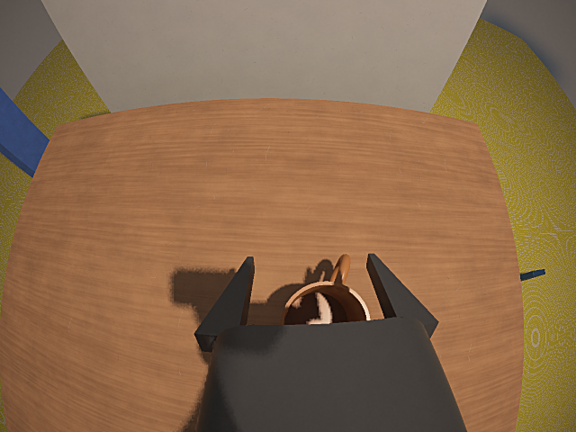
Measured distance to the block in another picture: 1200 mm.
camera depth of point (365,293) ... 288 mm
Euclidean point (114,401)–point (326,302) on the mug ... 319 mm
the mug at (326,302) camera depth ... 282 mm
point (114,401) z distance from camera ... 227 mm
